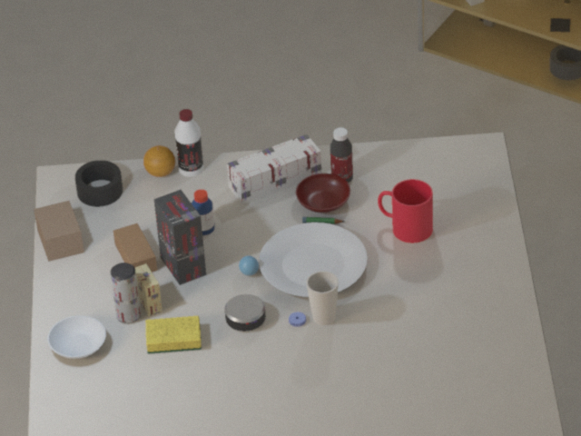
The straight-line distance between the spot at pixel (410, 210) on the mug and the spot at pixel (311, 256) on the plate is 24 cm.
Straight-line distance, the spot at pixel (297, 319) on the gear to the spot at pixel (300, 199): 37 cm.
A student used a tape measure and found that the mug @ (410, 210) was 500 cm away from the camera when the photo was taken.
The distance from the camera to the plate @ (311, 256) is 504 cm.
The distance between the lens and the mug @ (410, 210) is 500 cm.
